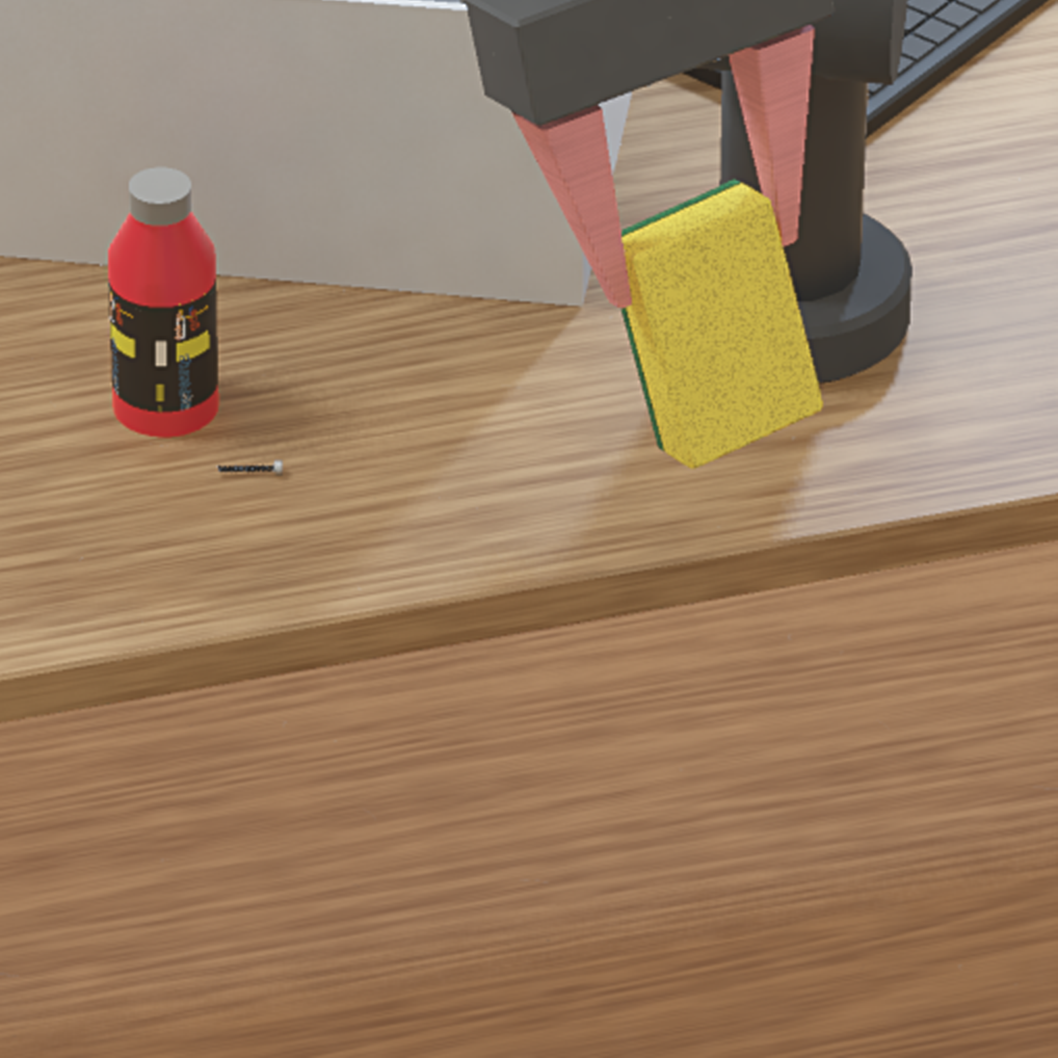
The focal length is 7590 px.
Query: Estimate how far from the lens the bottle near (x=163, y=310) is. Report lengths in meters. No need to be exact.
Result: roughly 3.6 metres
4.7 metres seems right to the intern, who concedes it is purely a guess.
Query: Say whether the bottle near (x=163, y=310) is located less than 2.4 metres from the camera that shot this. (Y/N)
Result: N
